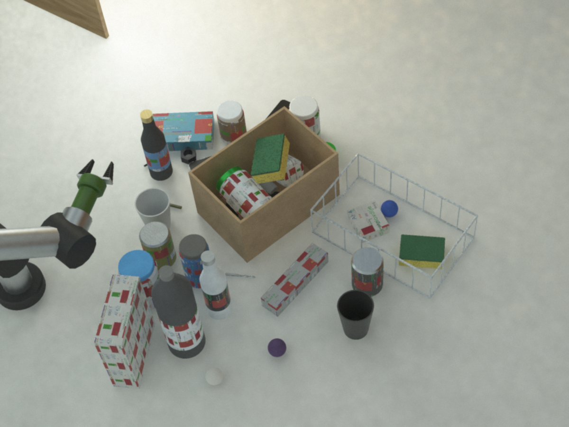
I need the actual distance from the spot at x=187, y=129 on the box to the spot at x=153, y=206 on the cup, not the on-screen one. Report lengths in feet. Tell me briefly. The distance is about 0.8 ft.
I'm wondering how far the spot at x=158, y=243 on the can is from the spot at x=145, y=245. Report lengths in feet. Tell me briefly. I get 0.1 ft.
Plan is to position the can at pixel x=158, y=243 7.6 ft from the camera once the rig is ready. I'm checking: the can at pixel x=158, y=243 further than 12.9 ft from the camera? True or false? false
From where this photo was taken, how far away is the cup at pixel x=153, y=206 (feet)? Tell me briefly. Approximately 8.7 ft.
